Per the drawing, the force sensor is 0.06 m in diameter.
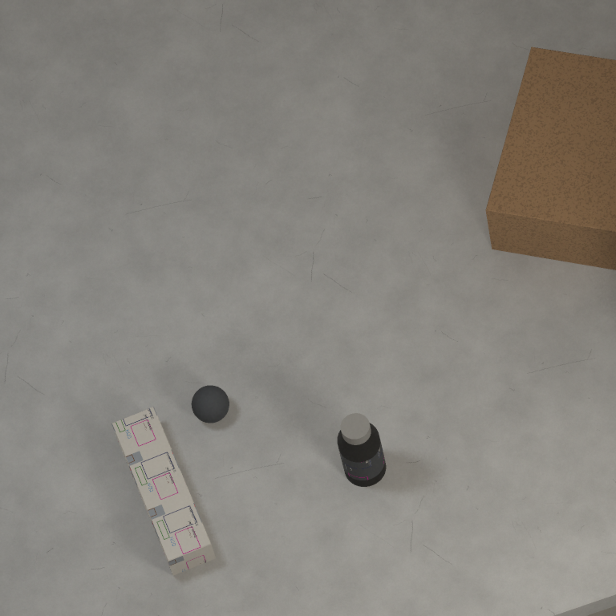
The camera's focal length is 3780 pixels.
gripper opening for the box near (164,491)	0.05 m
